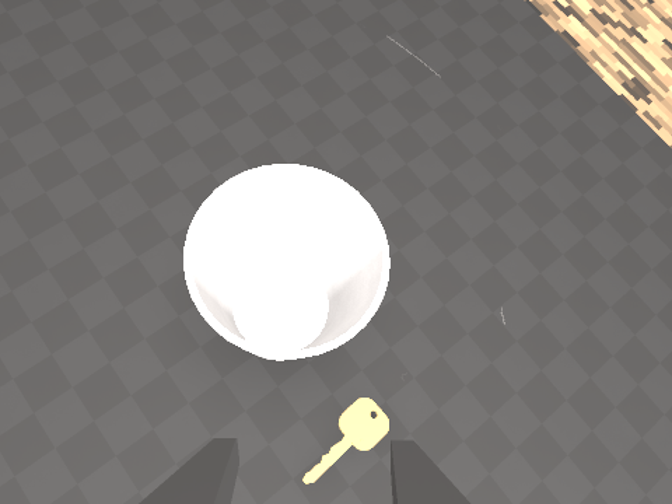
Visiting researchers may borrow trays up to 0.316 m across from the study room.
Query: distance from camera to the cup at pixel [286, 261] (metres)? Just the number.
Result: 0.307
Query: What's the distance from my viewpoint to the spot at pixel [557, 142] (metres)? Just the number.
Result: 0.364
